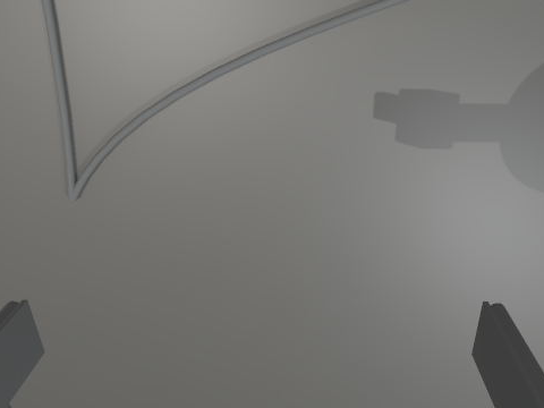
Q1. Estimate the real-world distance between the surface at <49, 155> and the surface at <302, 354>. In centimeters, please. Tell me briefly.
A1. Just about 28.3 cm.

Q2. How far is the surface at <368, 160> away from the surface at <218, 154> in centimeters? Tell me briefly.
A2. approx 11.7 cm

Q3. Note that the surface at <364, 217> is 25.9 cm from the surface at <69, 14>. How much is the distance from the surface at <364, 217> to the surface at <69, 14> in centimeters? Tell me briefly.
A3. Based on your figure, 25.9 cm.

